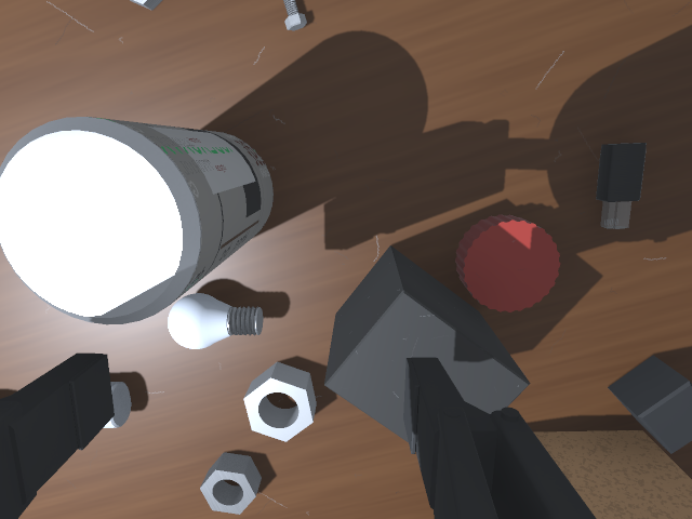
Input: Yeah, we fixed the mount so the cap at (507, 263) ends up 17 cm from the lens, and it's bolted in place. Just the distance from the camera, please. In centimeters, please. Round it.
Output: The camera is 17 cm from the cap at (507, 263).
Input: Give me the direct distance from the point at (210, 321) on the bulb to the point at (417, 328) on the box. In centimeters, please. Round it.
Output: I get 9 cm.
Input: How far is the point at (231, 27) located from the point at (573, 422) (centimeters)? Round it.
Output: 23 cm
